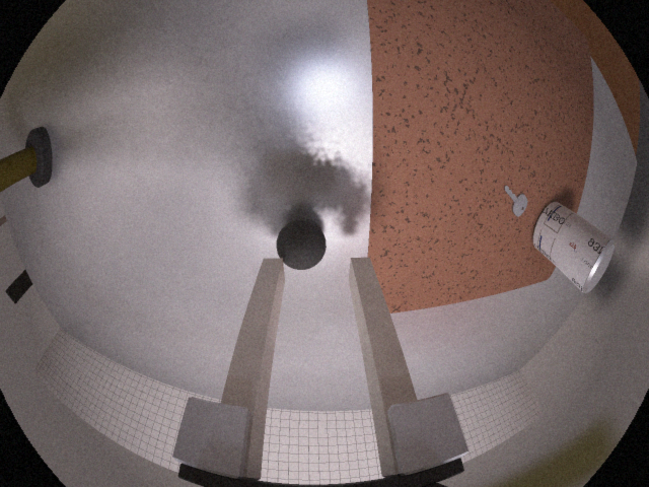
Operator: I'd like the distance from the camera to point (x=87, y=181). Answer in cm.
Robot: 14.3
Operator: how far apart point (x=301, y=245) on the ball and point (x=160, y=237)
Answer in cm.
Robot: 15.9
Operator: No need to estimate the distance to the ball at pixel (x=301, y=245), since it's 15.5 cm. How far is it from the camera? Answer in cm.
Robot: 15.5
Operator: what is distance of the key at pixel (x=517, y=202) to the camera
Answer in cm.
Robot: 17.7
